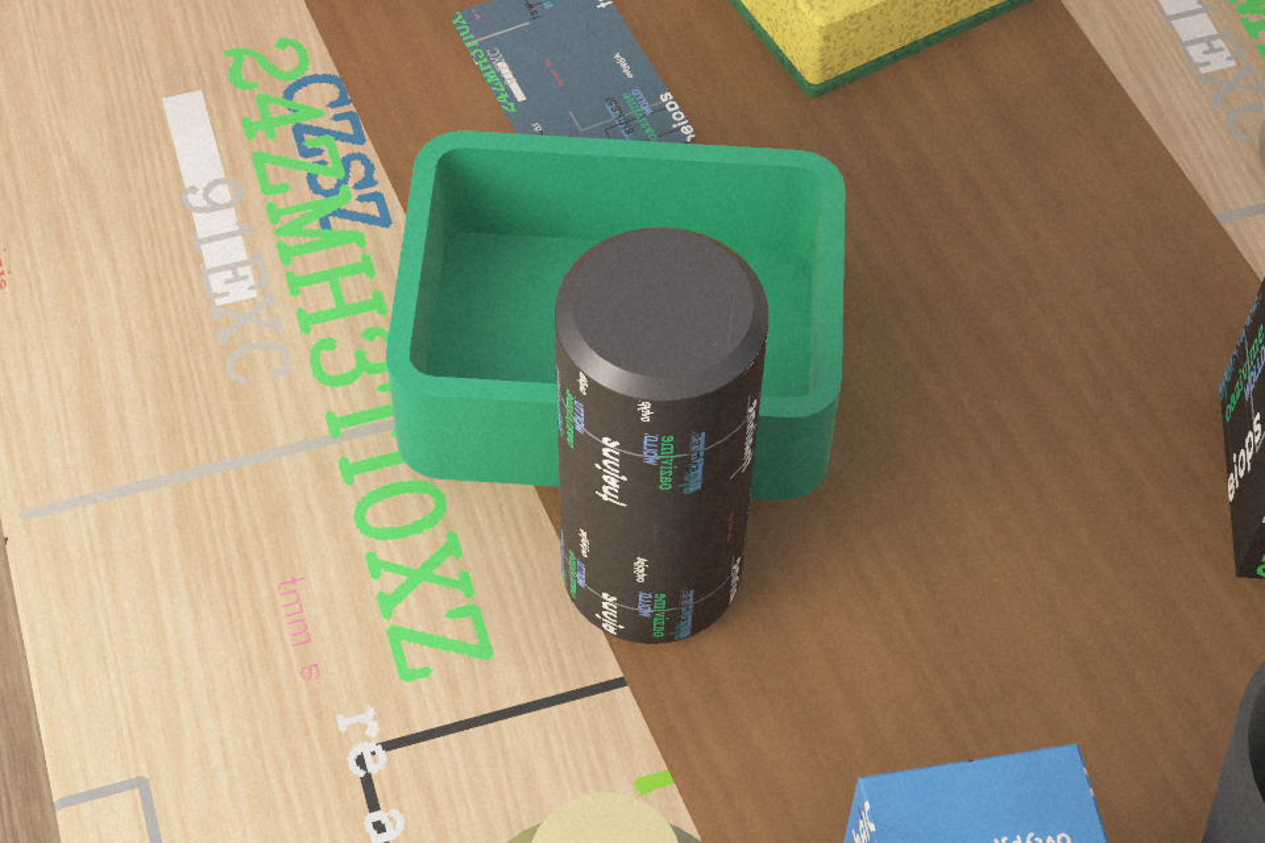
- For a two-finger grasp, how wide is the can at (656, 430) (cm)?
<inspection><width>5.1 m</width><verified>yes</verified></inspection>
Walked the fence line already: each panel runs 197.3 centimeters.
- About 5.1 centimeters, going by the photo. Is 5.1 m a typo?
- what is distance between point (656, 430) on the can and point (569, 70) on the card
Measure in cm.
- Approximately 25.1 centimeters
